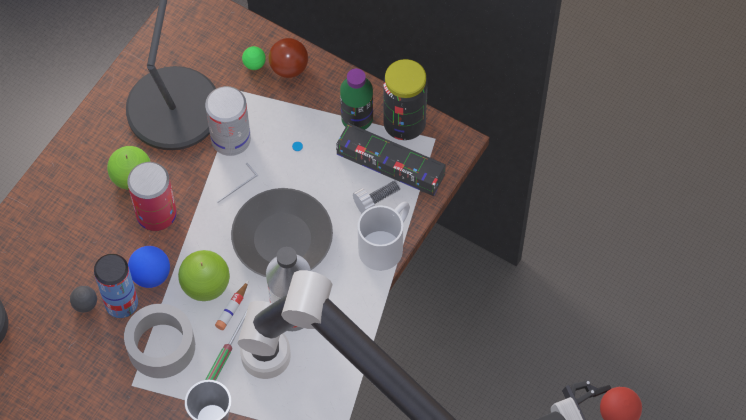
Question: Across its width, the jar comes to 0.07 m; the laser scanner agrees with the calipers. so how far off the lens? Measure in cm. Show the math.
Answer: True span = 7.0 cm (as stated)
Opposite edges: (383, 98), (426, 100)
Apparent span = sqrt((426 - 383)**2 + (100 - 98)**2) = 43 px
Focal length ~ 1850 px
Distance = focal length * true span / apparent span = 1850 * 7.0 / 43 = 301.2 cm
